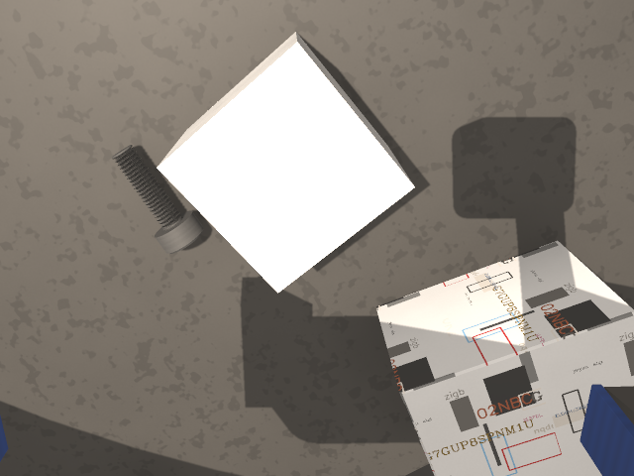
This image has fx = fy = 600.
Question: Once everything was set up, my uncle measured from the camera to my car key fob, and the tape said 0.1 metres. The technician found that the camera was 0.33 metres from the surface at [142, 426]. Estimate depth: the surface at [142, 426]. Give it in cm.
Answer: 33

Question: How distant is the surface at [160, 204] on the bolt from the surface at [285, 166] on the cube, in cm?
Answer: 8.2

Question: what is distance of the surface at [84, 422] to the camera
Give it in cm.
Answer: 32.8

